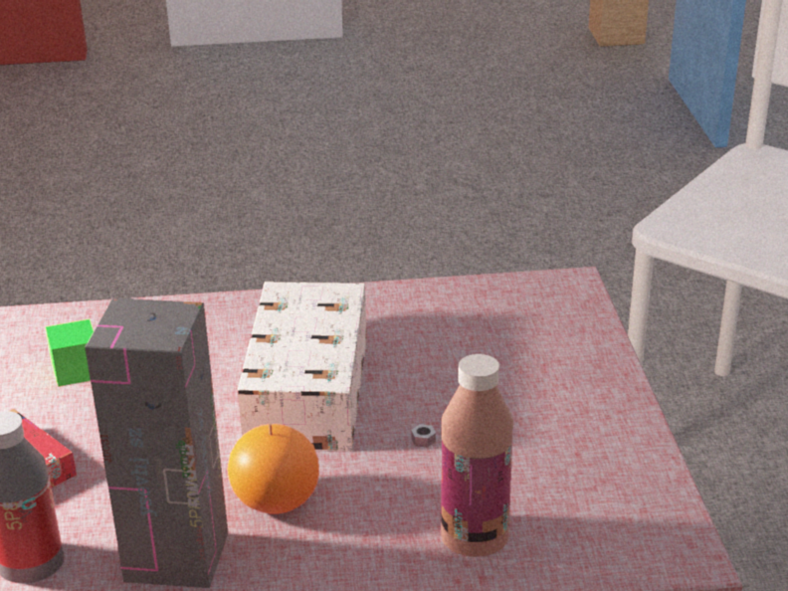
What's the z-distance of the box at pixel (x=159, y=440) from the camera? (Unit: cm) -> 104.9
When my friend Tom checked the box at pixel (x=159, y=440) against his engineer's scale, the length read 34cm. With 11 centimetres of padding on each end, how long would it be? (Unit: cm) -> 56
